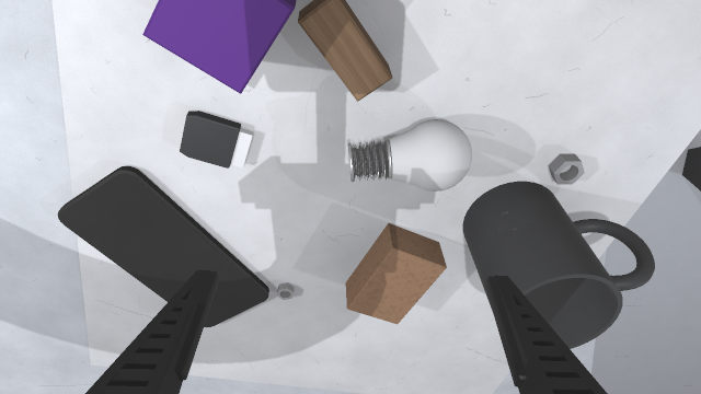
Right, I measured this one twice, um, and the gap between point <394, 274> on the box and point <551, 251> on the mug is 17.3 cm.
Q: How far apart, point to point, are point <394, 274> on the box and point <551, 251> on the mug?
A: 17.3 cm
